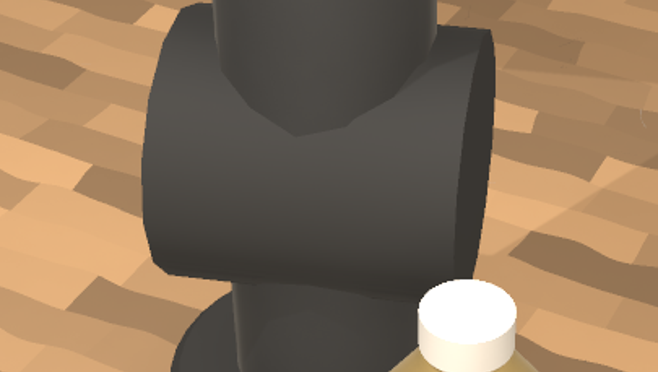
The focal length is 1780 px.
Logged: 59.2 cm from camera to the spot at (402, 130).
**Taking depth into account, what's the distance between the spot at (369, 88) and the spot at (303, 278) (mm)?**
I get 76 millimetres.

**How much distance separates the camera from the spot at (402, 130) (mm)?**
I'll go with the given 592 millimetres.

